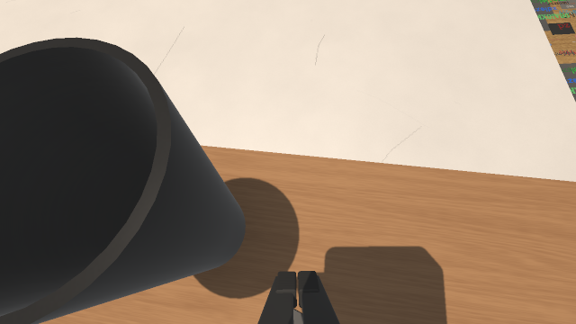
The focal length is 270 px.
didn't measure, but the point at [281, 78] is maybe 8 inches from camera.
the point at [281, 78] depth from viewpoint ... 7.8 inches
